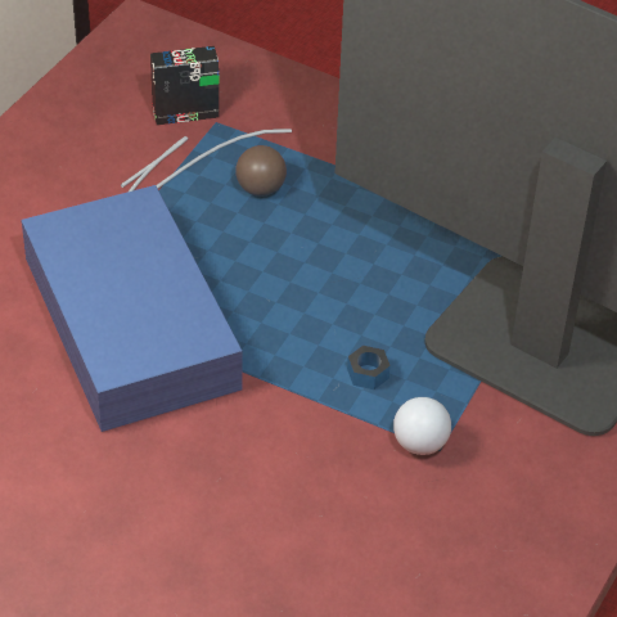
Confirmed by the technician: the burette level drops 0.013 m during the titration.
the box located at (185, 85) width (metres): 0.08
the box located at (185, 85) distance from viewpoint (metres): 2.09
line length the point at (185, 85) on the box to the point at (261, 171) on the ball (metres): 0.16
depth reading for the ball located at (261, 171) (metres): 2.01
